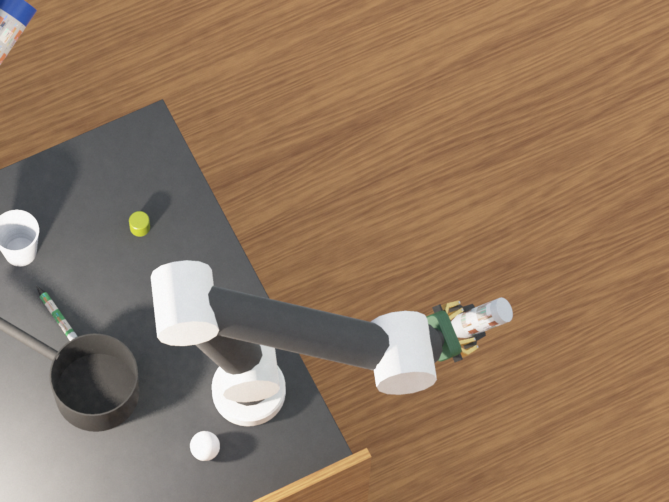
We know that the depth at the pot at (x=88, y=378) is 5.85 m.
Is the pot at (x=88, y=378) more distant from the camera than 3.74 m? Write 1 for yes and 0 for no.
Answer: 1
